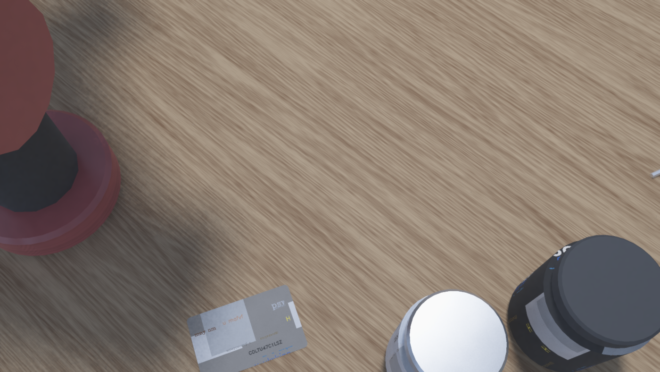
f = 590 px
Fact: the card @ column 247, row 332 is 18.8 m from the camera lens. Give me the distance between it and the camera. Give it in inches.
About 18.8 inches, going by the photo. Is 18.8 m a typo?
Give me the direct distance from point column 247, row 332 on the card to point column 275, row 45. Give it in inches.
11.3 inches.
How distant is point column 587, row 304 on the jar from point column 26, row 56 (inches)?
15.3 inches.
